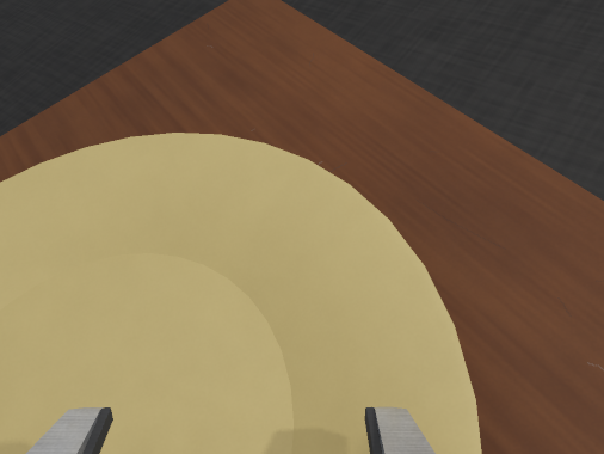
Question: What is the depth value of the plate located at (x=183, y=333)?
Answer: 0.179 metres from the camera.

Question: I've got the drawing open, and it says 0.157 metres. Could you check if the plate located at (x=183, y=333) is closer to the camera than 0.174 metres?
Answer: Yep

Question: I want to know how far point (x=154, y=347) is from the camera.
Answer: 0.156 metres from the camera.

